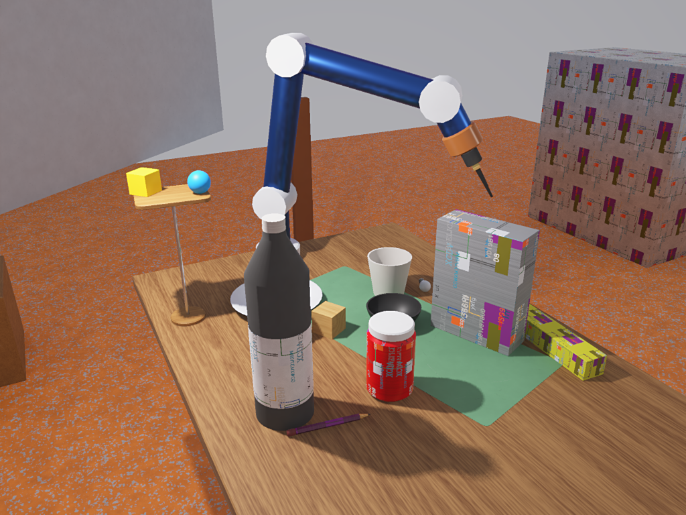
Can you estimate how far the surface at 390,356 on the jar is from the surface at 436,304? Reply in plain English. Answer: The distance from the surface at 390,356 on the jar to the surface at 436,304 is 24.7 cm.
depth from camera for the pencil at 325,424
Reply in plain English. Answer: The range from the camera to the pencil at 325,424 is 84.3 cm.
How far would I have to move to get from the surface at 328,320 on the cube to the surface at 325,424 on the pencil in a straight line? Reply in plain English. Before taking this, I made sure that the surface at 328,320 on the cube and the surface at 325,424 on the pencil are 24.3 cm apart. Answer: The segment joining the surface at 328,320 on the cube and the surface at 325,424 on the pencil has a length of 24.3 cm.
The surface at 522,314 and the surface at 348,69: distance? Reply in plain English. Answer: Straight-line distance, the surface at 522,314 to the surface at 348,69: 57 cm.
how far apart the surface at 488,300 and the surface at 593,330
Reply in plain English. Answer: The segment joining the surface at 488,300 and the surface at 593,330 has a length of 183.8 cm.
